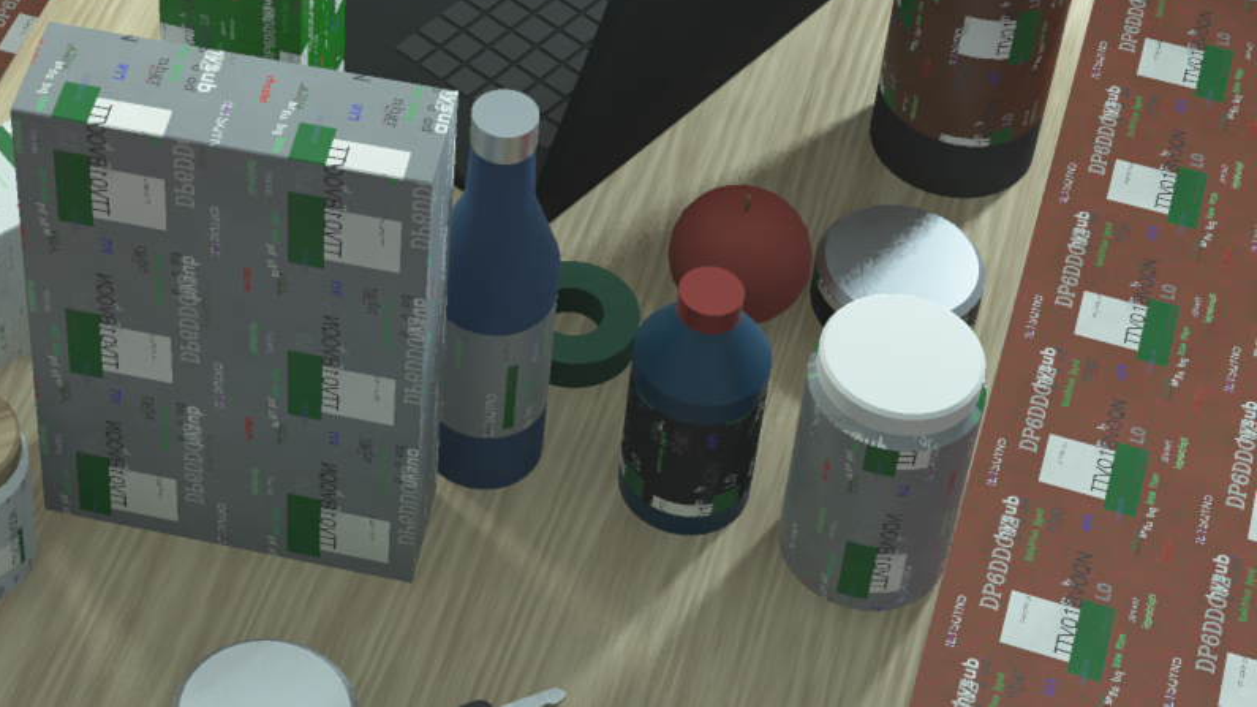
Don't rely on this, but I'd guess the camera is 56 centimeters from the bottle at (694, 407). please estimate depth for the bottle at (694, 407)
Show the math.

Physical span ~ 6.2 cm
Edges: (629, 390), (763, 410)
Span in the image = sqrt((763 - 629)**2 + (410 - 390)**2) = 135 px
Focal length ~ 3070 px
Distance = focal length * physical span / span in the image = 3070 * 6.2 / 135 = 141.0 cm
